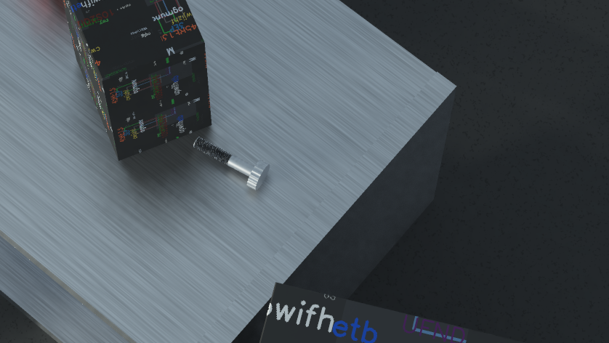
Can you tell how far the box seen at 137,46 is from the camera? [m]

1.148 meters.

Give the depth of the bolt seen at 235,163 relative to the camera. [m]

1.244 meters.

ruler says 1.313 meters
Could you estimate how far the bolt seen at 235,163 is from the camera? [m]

1.313 meters.

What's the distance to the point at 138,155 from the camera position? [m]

1.329 meters.

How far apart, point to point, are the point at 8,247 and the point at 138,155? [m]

0.235 meters.

